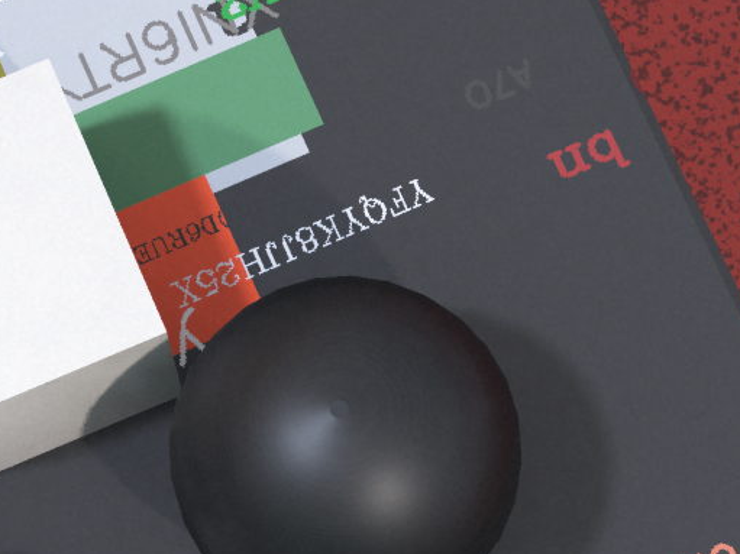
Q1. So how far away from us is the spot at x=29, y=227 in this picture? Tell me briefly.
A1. Somewhere near 0.771 m.

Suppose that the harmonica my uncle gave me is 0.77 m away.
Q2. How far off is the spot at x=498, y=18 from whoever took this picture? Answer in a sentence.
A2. Its depth is about 0.821 m.

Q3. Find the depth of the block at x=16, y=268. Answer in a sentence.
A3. The block at x=16, y=268 sits about 0.769 m away.

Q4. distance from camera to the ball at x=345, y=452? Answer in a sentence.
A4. I'd say 0.744 m.

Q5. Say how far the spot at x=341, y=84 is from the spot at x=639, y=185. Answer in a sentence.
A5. My estimate is 0.054 m.

